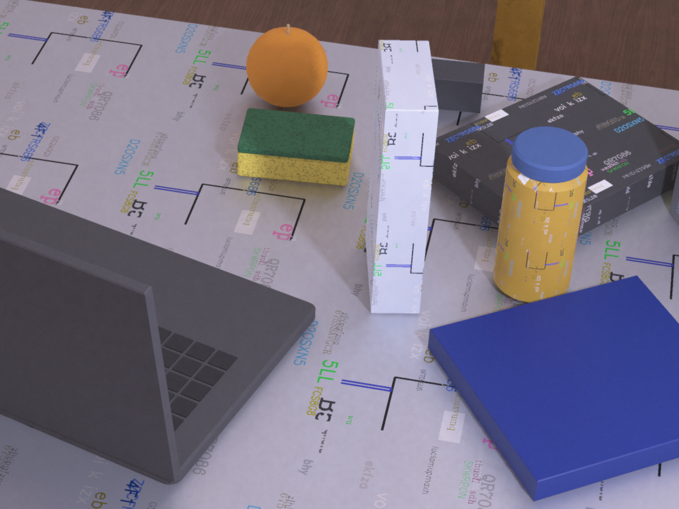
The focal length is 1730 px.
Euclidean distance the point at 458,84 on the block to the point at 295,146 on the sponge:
180 millimeters.
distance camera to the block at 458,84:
1554 millimeters.
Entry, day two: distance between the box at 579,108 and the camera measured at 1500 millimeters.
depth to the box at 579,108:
1500 millimeters.
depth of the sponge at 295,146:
1436 millimeters.
